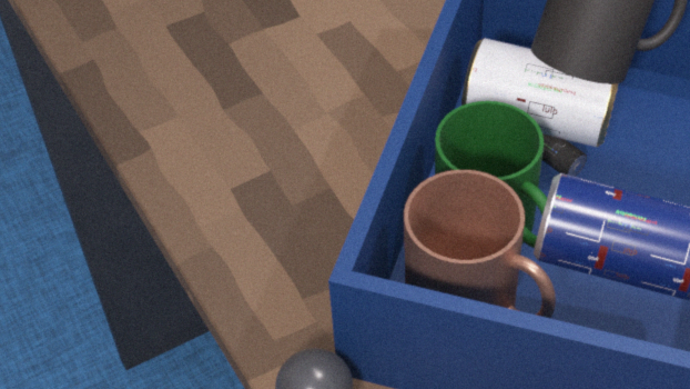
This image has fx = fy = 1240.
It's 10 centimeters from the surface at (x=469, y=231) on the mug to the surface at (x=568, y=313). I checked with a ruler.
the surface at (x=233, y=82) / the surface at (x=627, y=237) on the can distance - 42.9 centimeters.
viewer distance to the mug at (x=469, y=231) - 95 centimeters.
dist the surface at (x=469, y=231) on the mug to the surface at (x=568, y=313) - 10 centimeters.
